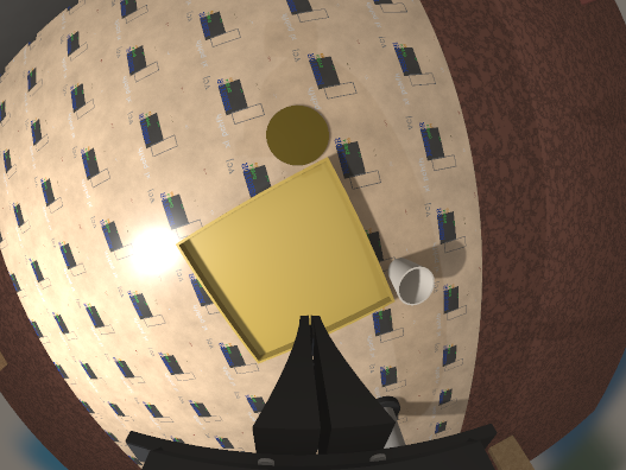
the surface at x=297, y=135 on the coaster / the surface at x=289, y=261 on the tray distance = 8 inches.
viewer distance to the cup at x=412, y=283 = 18 inches.
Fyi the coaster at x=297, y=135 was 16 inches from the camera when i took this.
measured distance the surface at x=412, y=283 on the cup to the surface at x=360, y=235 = 5 inches.
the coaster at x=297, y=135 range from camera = 16 inches.
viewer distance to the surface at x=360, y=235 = 18 inches.
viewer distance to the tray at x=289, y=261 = 18 inches.
